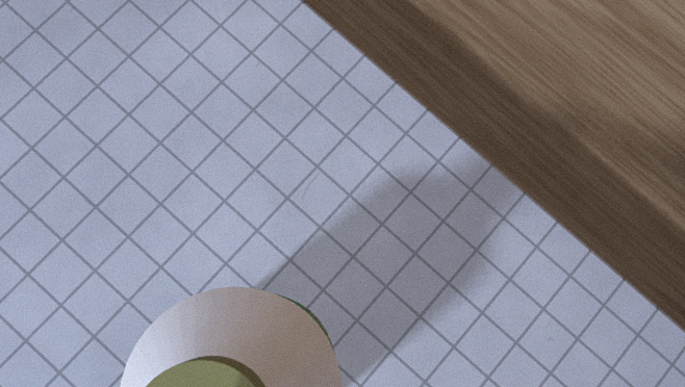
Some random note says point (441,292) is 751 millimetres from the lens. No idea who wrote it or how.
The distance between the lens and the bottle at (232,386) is 125 millimetres.
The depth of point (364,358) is 280 millimetres.
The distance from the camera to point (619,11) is 298 millimetres.
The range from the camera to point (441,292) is 288 millimetres.
